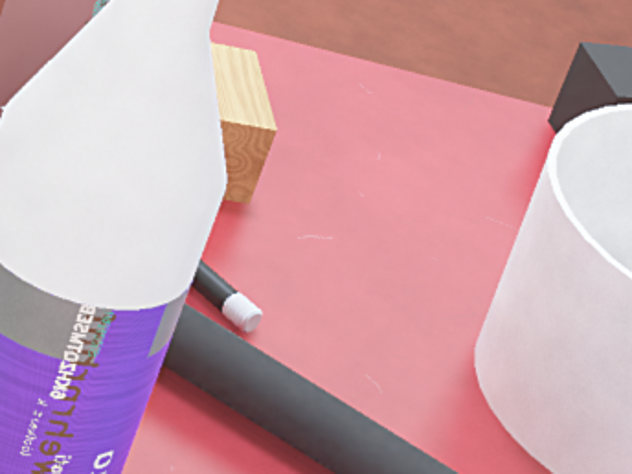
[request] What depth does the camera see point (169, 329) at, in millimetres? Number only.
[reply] 1231
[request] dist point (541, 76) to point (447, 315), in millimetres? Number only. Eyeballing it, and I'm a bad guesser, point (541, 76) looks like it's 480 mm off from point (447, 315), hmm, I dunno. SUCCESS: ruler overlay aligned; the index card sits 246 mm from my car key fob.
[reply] 2094
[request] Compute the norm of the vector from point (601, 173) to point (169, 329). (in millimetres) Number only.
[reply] 375
